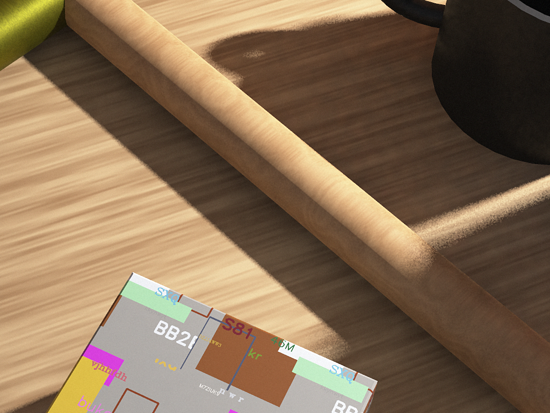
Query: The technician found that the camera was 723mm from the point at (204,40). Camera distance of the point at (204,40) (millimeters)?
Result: 723mm
